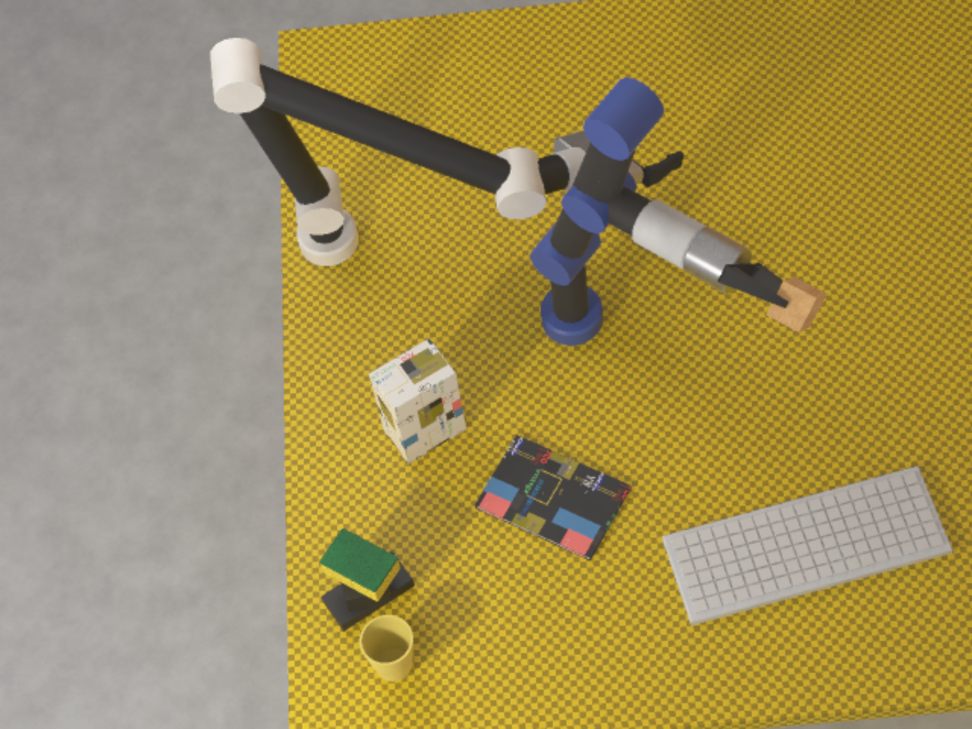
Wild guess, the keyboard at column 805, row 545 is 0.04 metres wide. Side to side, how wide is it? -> Approximately 0.13 metres.
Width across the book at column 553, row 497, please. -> Approximately 0.12 metres.
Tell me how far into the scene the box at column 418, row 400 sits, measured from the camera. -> Approximately 2.96 metres.
